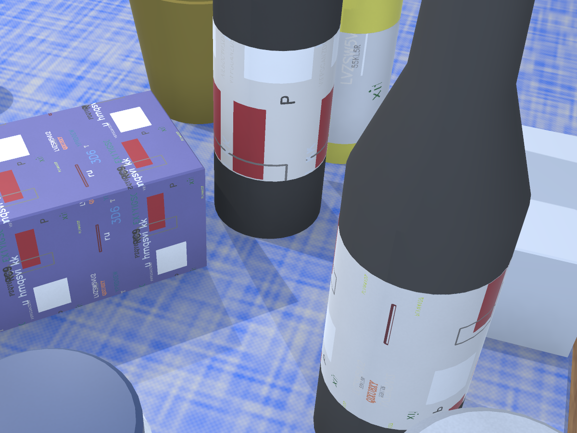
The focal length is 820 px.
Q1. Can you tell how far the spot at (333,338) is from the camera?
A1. 30.3 cm.

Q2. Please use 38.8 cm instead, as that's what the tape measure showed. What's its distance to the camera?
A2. 38.8 cm.

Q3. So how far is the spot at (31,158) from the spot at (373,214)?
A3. 24.7 cm.

